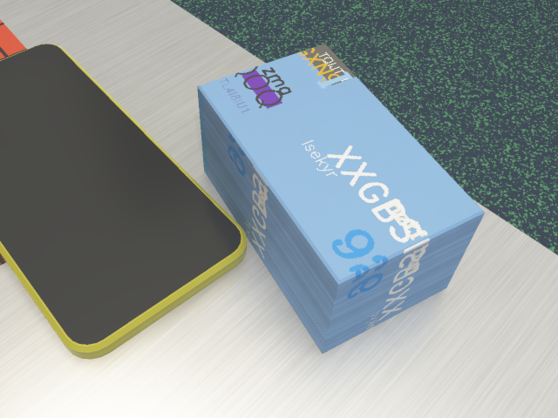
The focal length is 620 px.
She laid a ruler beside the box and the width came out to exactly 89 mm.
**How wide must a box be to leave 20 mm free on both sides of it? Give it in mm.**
129 mm

